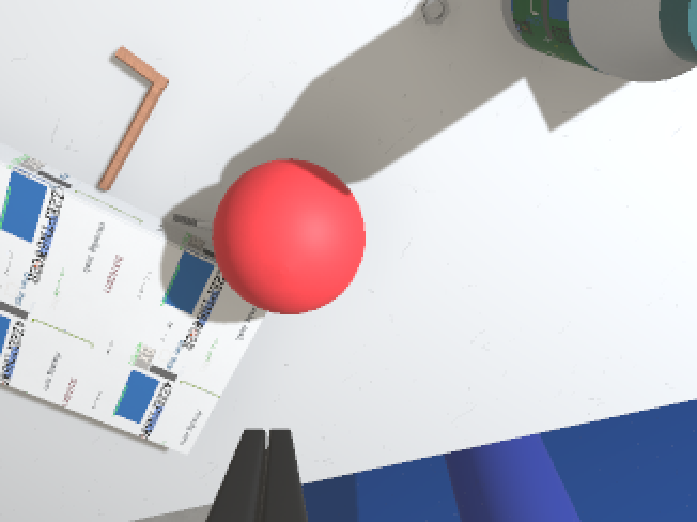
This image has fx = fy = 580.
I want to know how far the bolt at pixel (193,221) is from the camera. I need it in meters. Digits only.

0.282

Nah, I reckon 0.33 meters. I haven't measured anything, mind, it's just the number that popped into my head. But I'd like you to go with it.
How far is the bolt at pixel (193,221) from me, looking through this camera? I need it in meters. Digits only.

0.282

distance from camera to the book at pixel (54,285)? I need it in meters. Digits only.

0.276

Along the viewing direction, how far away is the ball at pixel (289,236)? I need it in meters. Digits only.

0.224

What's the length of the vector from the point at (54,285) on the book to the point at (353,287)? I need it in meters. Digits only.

0.15

